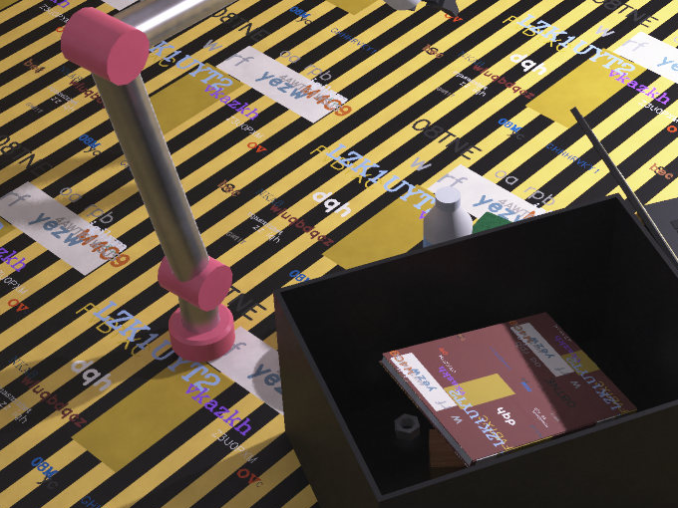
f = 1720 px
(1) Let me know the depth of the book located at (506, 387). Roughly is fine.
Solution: 6ft.
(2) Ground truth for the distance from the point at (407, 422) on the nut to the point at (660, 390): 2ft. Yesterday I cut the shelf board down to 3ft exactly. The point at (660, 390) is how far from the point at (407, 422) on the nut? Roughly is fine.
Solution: 2ft.
